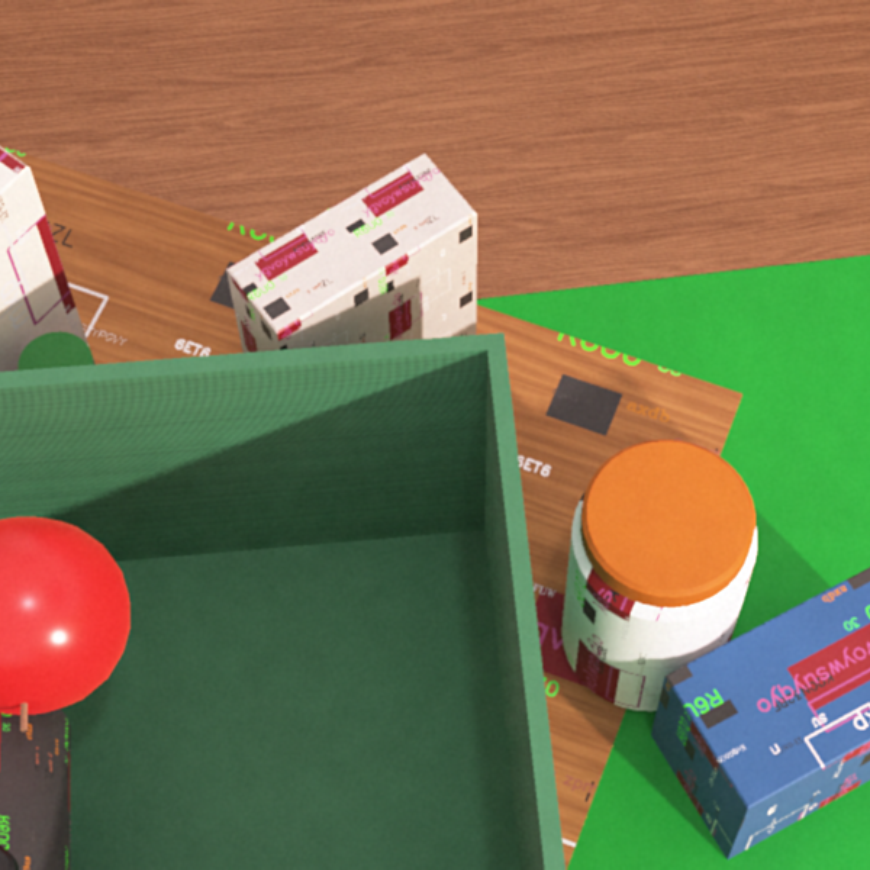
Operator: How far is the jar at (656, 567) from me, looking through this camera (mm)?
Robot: 798 mm
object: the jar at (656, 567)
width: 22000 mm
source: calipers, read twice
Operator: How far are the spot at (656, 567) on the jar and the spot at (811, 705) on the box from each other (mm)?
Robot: 94 mm
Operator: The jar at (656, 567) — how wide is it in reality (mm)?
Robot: I think there's been a mix-up: it looks like 71 mm, not 22000 mm.
